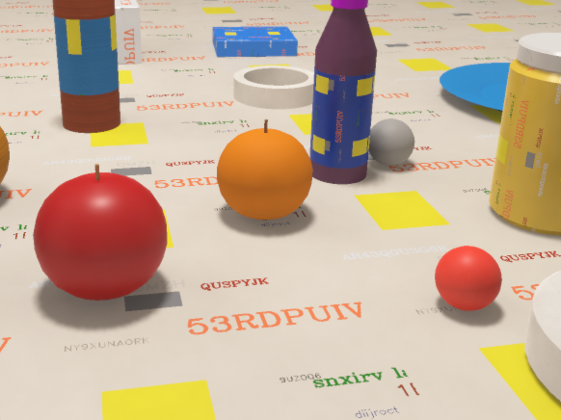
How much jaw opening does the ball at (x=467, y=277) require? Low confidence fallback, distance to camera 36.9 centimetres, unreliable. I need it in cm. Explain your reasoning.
Depth ~ 45.1 cm
Edge pixels: (444, 254), (492, 302)
Span in pixels = sqrt((492 - 444)**2 + (302 - 254)**2) = 68 px
Focal length ~ 750 px
True span = depth * span in pixels / focal length = 45.1 * 68 / 750 = 4.1 cm
